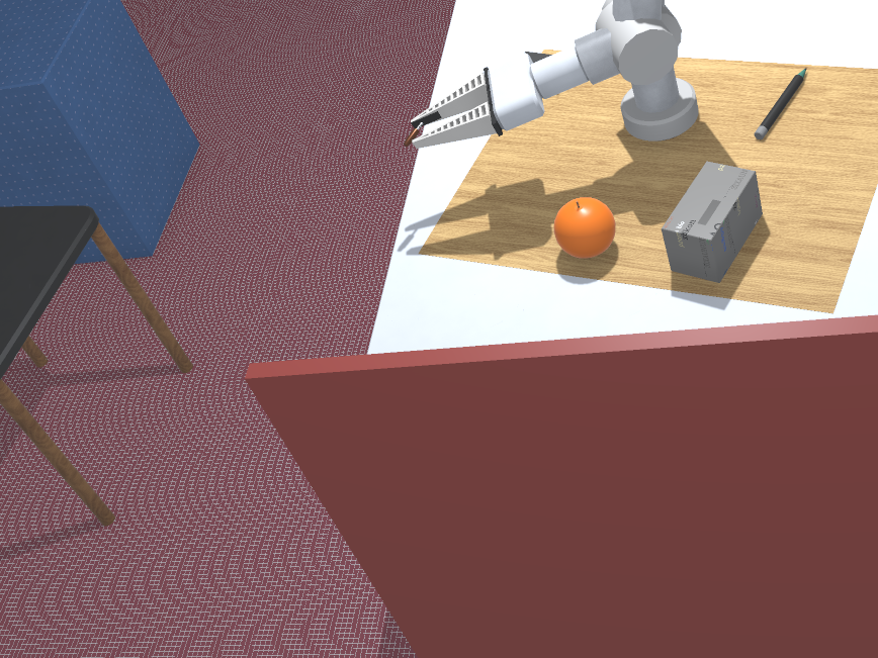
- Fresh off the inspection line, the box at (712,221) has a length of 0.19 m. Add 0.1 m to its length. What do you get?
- It works out to 0.29 m.
